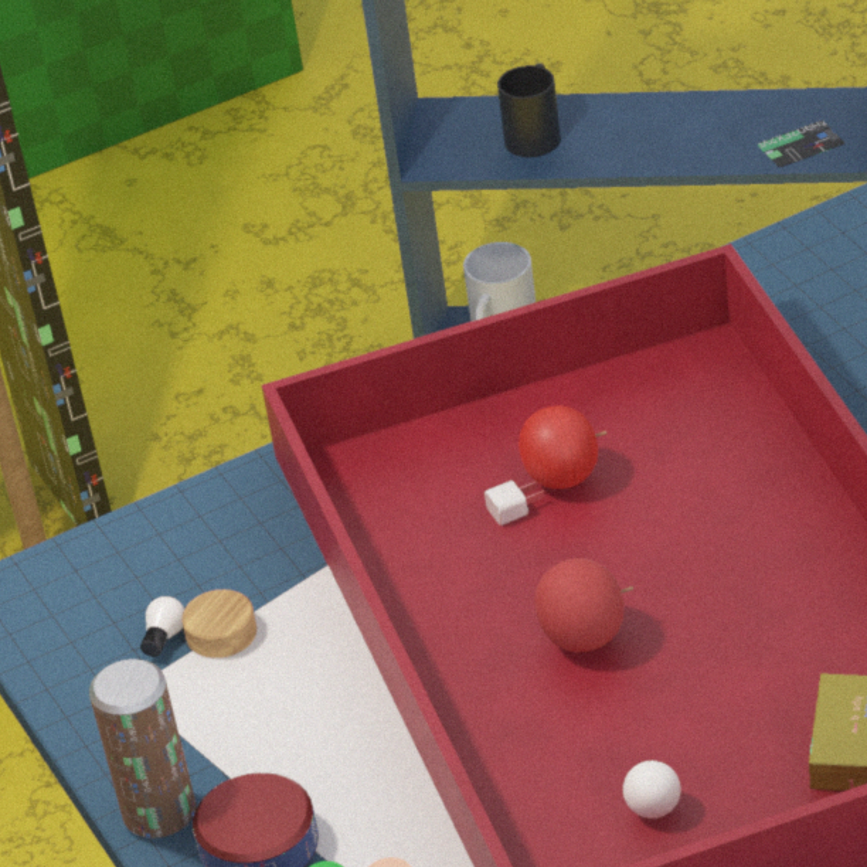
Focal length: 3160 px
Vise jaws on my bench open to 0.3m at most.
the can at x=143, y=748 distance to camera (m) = 2.2
